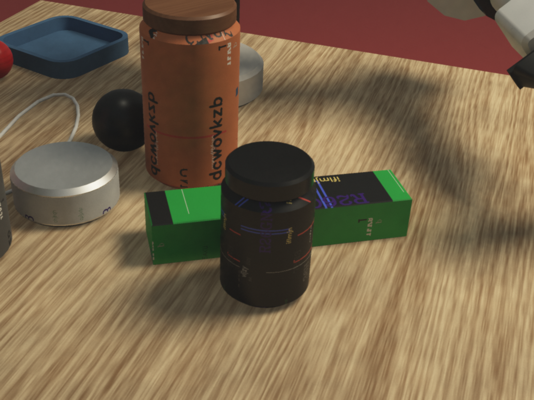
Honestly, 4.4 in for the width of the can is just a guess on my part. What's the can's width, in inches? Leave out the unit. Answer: 3.3
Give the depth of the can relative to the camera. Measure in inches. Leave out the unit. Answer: 24.5
